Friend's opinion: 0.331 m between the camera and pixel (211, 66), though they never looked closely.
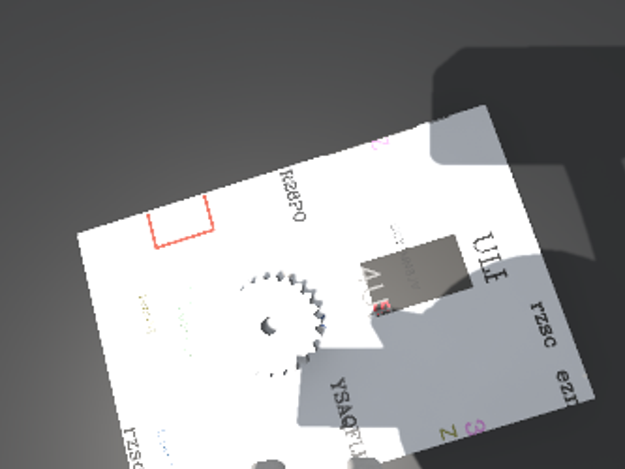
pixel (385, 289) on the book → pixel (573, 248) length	0.089 m
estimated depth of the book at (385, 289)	0.238 m
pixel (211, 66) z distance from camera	0.275 m
